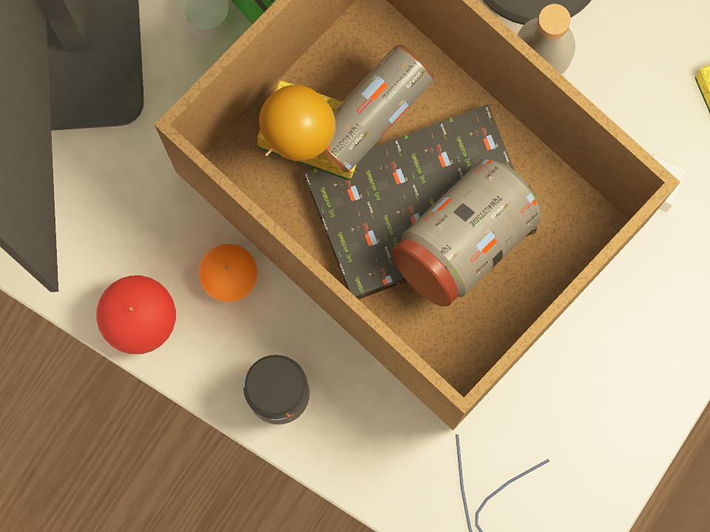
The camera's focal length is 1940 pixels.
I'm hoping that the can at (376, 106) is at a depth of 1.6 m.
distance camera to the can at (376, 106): 1.9 m.
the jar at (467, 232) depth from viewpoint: 1.9 m.
